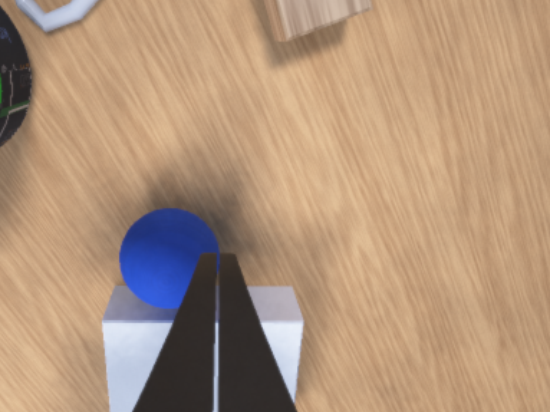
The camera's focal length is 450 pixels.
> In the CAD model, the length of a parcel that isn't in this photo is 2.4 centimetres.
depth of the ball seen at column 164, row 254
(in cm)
The distance from the camera to the ball seen at column 164, row 254 is 16.9 centimetres.
